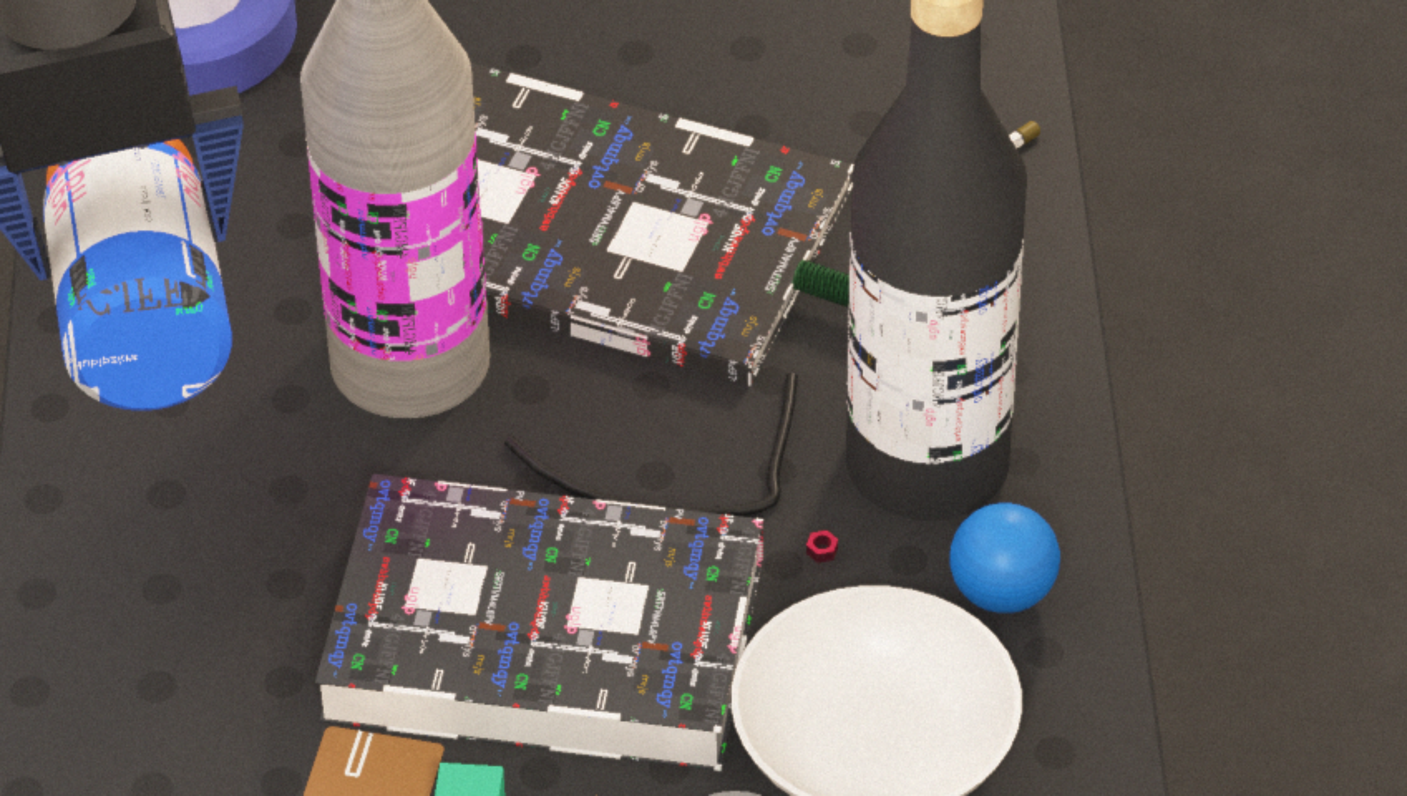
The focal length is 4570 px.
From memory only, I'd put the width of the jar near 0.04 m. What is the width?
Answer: 0.07 m.
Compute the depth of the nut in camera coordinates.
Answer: 2.08 m.
